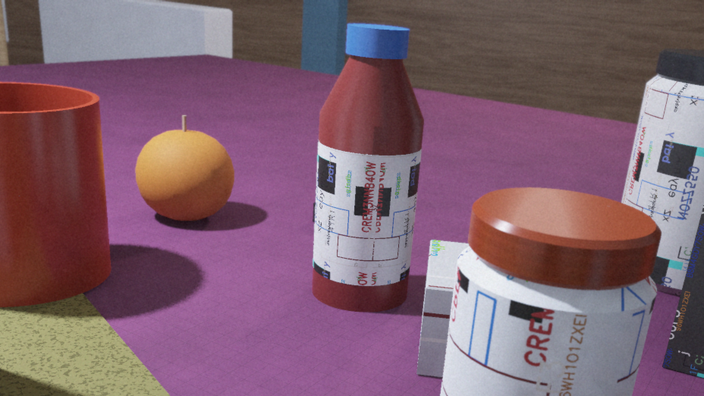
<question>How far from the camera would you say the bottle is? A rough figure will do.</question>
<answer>Around 36cm</answer>
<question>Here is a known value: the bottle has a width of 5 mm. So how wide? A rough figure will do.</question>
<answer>5 mm can't be right. It looks like about 5cm.</answer>
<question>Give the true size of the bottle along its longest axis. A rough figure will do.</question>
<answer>Around 14cm</answer>
